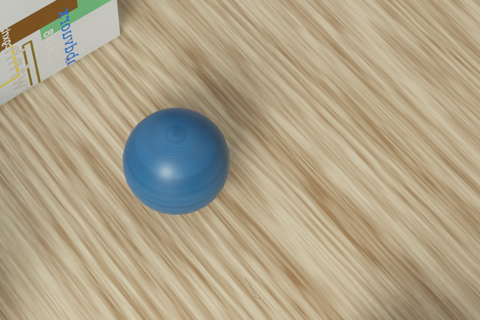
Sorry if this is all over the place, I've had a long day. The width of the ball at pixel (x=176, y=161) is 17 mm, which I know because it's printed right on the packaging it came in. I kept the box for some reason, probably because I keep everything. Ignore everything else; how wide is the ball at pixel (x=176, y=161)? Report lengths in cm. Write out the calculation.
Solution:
True span = 1.7 cm (given)
No estimate is needed, so the answer is 1.7 cm.
